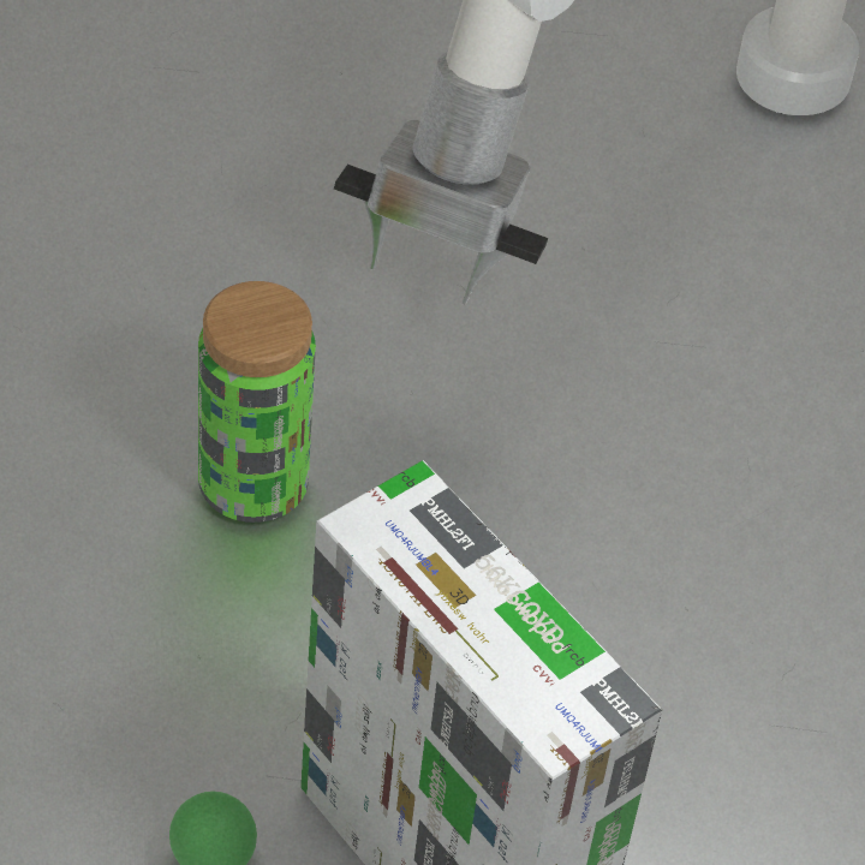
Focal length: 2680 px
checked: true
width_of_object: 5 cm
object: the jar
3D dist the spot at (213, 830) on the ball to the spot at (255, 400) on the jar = 19 cm
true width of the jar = 5 cm
